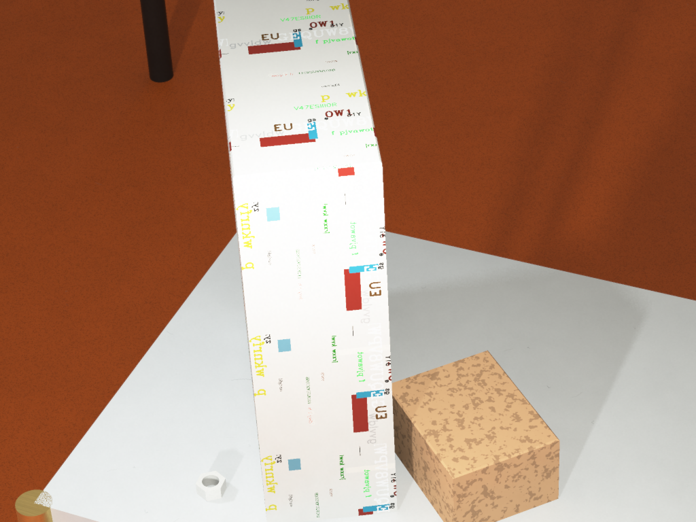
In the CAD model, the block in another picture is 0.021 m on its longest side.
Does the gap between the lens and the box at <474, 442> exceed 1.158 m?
nope
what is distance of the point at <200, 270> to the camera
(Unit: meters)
2.16
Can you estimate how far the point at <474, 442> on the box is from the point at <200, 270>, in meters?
1.197
